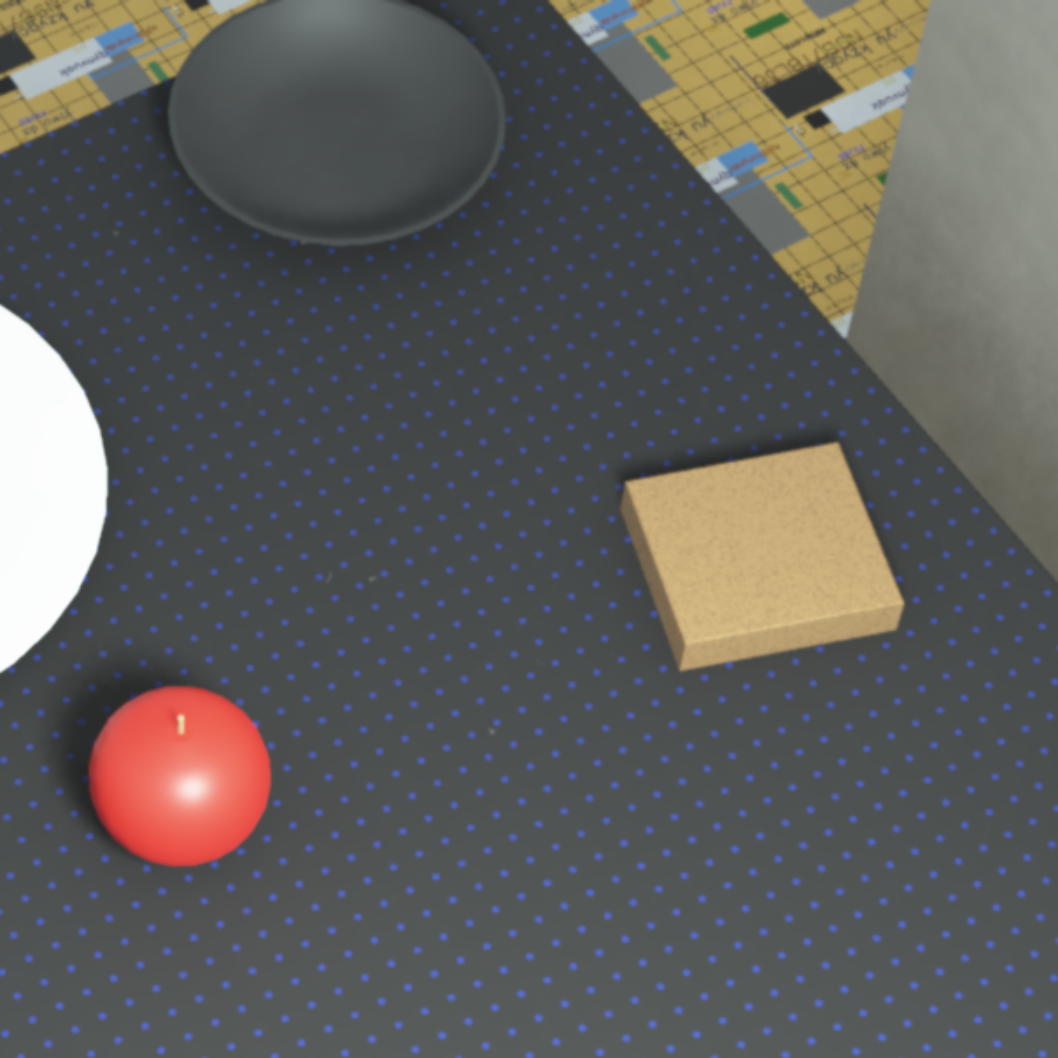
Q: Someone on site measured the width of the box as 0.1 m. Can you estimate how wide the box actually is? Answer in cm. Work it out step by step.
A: True size ≈ 10.0 cm, as given
Answer: 10.0 cm
